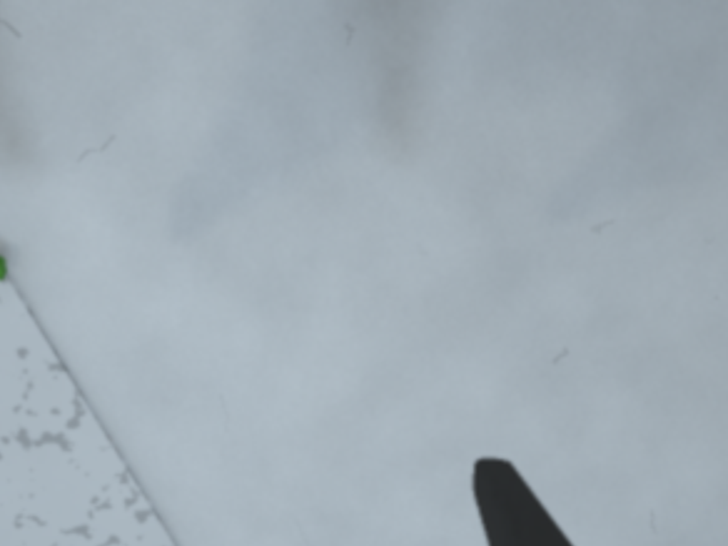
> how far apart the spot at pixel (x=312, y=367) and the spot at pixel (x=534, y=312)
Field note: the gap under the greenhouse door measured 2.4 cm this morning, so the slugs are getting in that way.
5.2 cm.
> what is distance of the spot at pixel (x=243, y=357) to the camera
16.8 cm.
